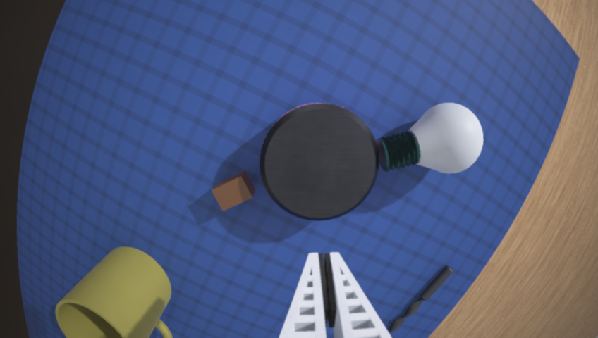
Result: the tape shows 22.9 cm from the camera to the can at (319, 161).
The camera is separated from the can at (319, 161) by 22.9 cm.
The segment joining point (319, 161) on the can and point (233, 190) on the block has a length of 8.1 cm.
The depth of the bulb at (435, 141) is 21.5 cm.
